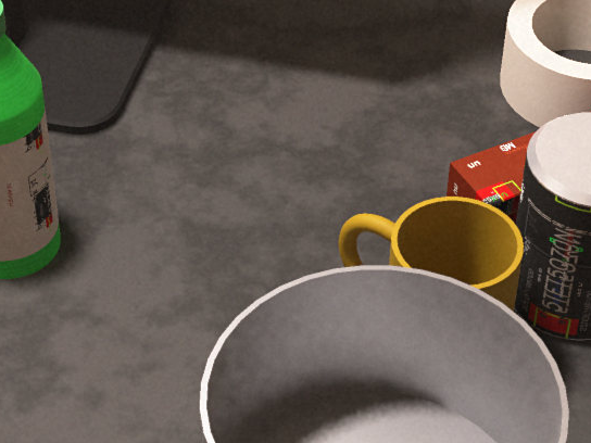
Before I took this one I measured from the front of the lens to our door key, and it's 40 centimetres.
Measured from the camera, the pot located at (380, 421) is 85 centimetres away.
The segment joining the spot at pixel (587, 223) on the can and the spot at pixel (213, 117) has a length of 29 centimetres.
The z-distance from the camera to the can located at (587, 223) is 83 centimetres.
